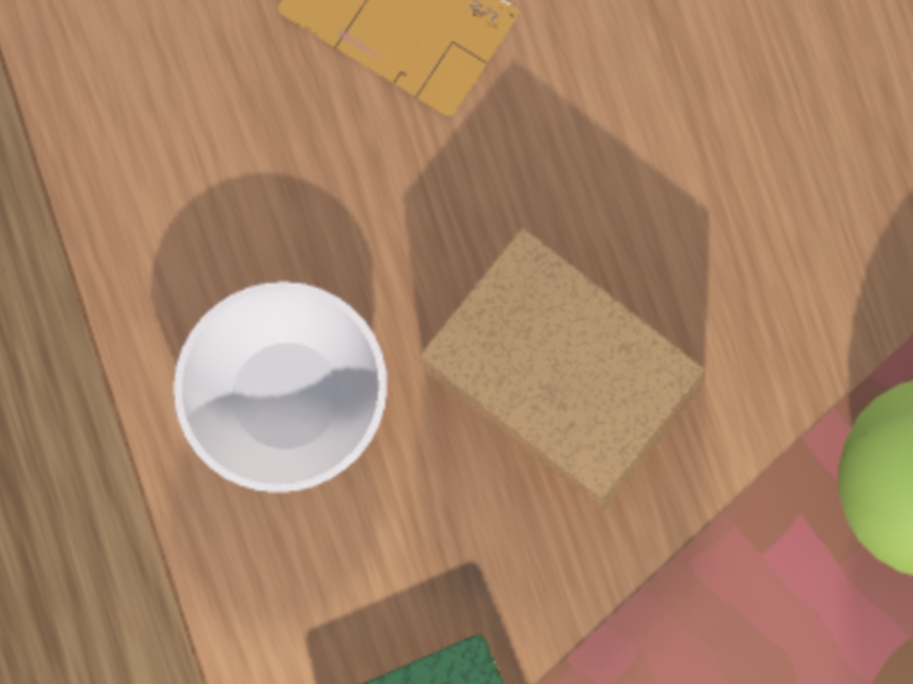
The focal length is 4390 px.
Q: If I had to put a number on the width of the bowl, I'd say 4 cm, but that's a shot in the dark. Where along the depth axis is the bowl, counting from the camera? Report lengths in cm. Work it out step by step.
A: Physical span ~ 8.4 cm
Opposite edges: (176, 388), (386, 388)
Span in pixels = 386 - 176 = 210 px
Distance = focal length * physical span / span in pixels = 4390 * 8.4 / 210 = 175.6 cm
